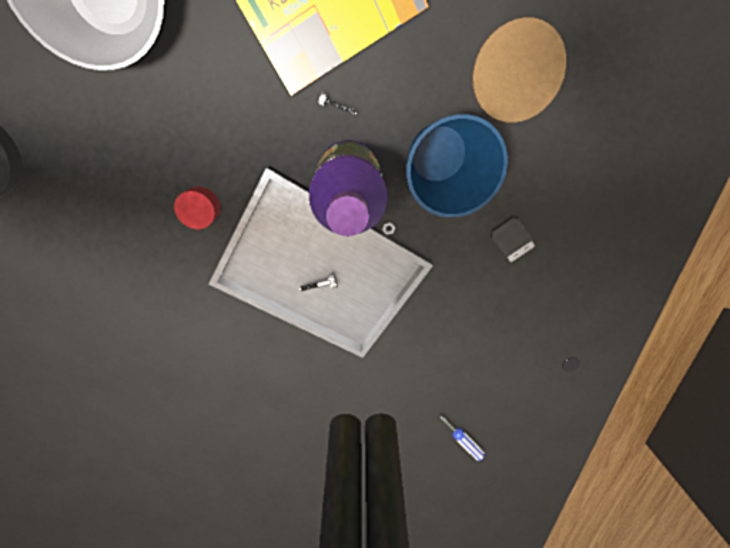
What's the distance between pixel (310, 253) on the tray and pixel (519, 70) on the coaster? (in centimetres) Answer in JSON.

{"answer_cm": 29.2}

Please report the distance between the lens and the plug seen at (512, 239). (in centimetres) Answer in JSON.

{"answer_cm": 45.1}

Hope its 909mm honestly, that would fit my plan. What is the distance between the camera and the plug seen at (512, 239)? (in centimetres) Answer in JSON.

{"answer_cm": 45.1}

